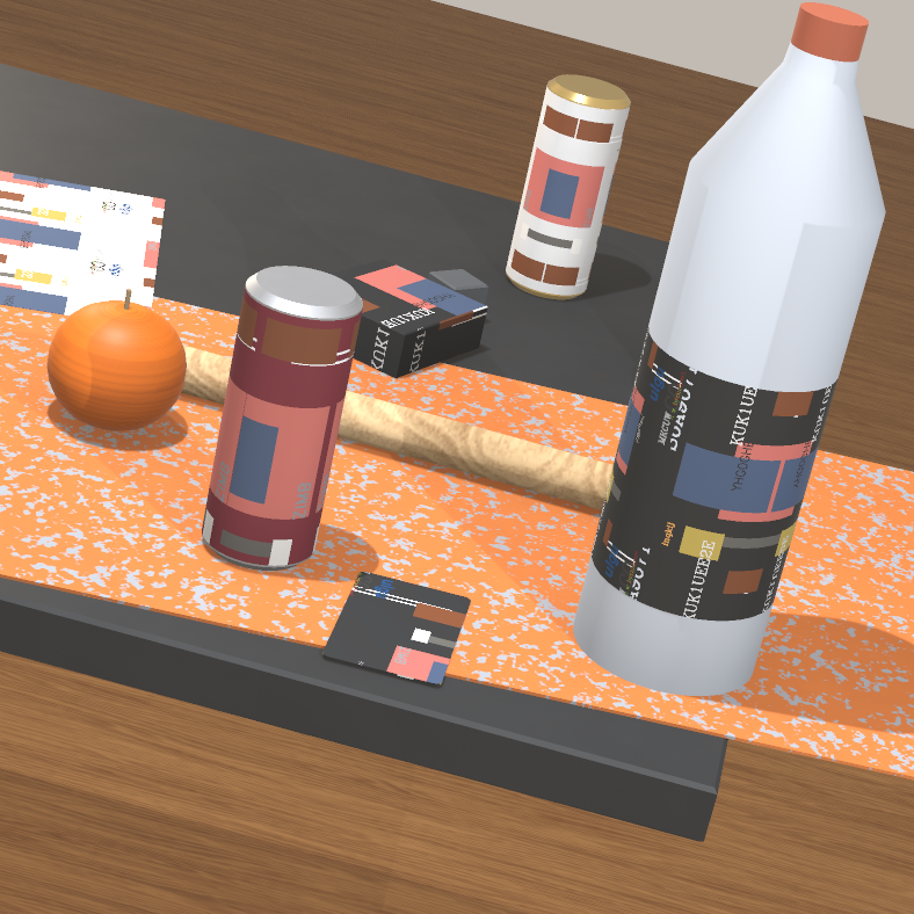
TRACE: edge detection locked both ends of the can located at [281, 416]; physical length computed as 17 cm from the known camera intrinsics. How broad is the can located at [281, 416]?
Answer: 6.3 cm
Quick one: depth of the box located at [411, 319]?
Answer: 164.2 cm
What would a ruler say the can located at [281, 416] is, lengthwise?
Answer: 17 cm
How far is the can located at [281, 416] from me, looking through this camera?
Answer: 130 cm
